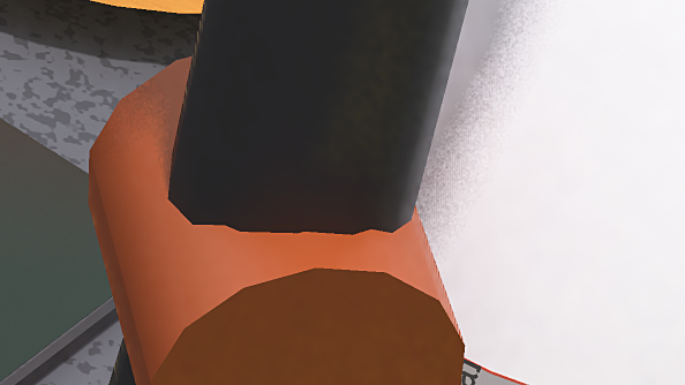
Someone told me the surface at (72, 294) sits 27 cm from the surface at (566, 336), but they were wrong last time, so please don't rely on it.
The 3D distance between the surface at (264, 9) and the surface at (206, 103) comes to 2.5 cm.
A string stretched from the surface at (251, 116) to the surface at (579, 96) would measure 6.9 cm.
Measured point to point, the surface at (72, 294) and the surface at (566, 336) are 24.6 cm apart.
